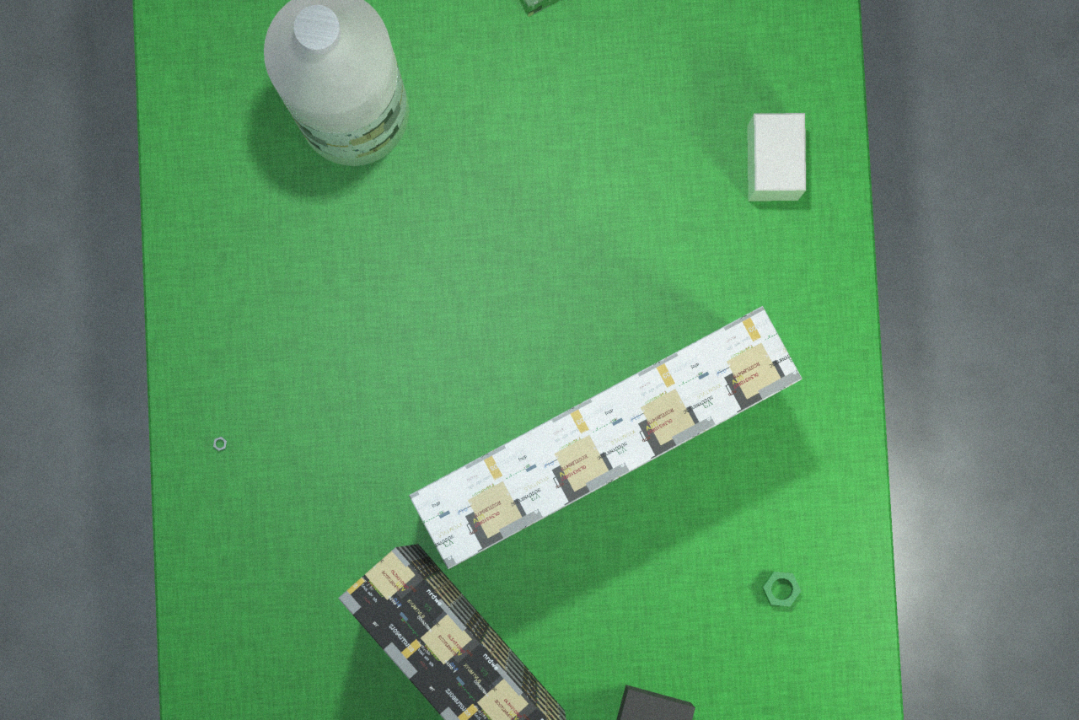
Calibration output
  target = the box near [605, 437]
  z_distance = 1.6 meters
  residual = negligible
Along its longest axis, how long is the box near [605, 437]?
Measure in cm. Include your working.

Distance from the camera ≈ 160.0 cm, as given
Edges: (428, 532), (782, 343)
Size in pixels = √((782 - 428)² + (532 - 343)²) = 401 px
Focal length ≈ 2330 px
True size = distance from the camera · size in pixels / focal length = 160.0 · 401 / 2330 = 27.5 cm
